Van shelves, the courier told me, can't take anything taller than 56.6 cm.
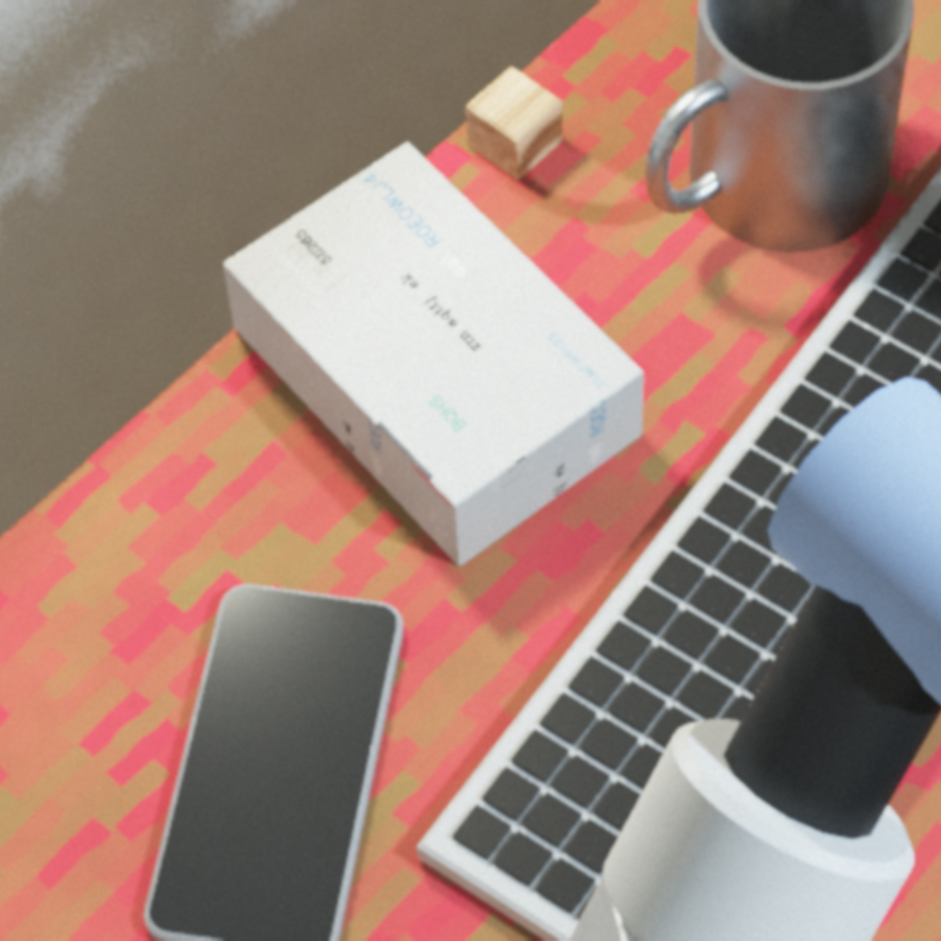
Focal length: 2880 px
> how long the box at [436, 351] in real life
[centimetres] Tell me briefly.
around 15.8 cm
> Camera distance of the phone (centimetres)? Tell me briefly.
Roughly 109.6 cm.
